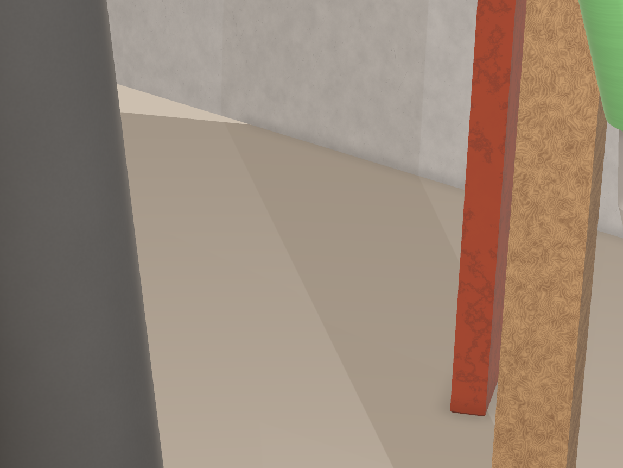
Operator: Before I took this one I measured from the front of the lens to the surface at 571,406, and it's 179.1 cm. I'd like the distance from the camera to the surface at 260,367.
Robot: The depth is 259.4 cm.
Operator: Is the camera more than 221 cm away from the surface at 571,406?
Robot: nope
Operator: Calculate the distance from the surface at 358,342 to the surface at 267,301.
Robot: 21.7 cm
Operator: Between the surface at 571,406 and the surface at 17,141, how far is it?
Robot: I get 150.7 cm.
